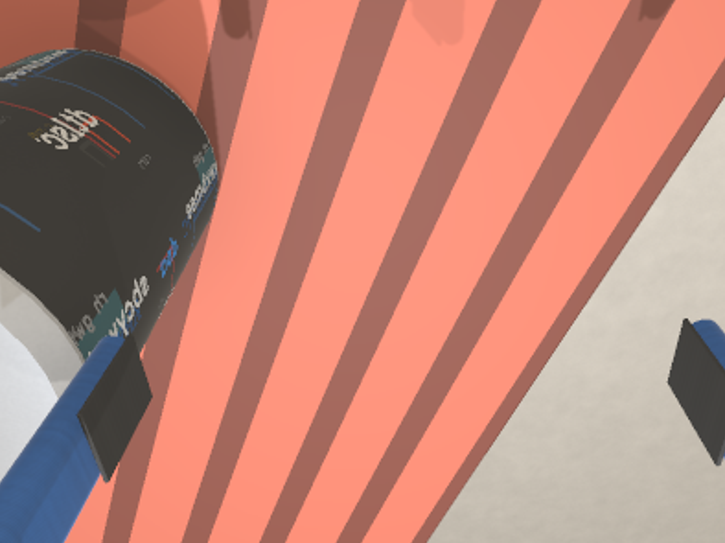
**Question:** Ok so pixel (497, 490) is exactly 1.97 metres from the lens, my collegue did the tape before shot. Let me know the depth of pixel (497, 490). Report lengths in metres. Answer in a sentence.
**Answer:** The stated value is 1.97 metres.

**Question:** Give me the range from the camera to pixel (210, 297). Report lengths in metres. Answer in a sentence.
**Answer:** The camera is 0.269 metres from pixel (210, 297).

